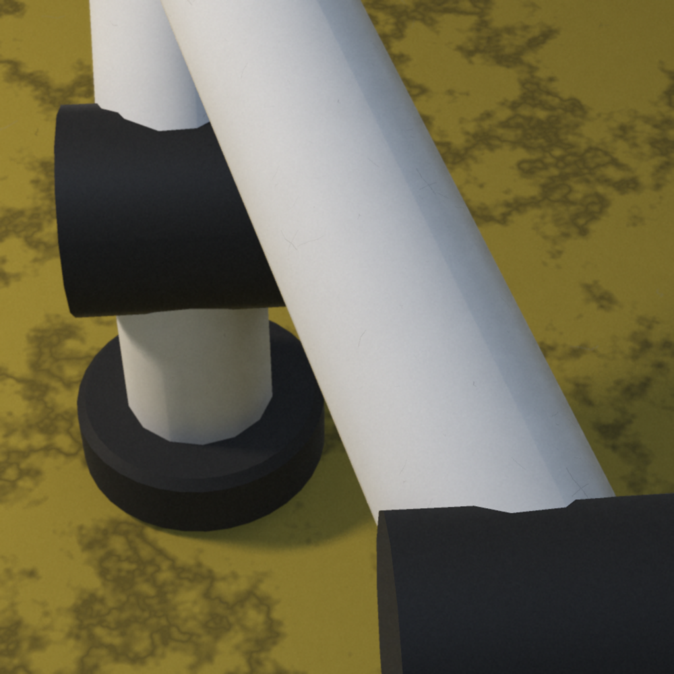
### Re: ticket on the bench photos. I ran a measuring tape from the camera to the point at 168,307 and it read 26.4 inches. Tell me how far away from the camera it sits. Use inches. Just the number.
26.4

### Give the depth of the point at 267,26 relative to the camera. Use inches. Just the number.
22

